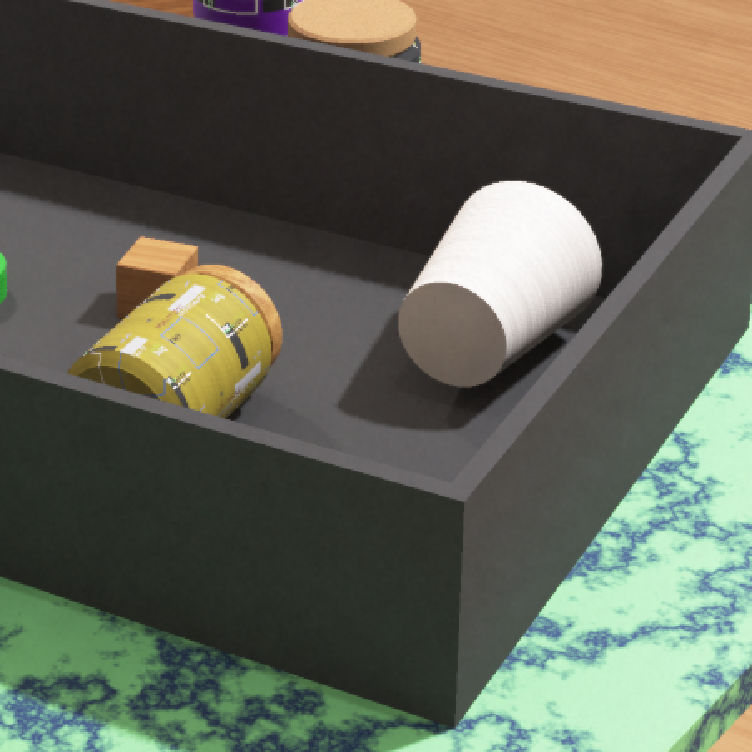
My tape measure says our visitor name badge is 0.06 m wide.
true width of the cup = 0.07 m.
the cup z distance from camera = 1.35 m.
